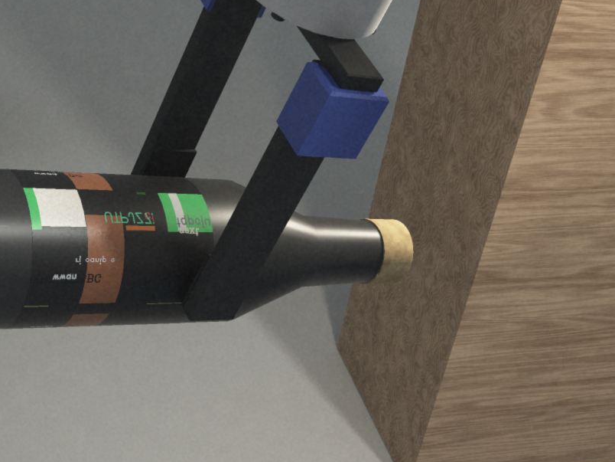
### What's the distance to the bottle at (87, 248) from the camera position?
~40.4 cm

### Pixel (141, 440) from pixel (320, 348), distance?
~37 cm

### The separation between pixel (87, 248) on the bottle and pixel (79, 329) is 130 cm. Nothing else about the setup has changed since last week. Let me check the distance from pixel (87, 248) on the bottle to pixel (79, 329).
130 cm

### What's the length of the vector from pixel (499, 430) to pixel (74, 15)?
~151 cm

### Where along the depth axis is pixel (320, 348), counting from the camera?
~169.8 cm

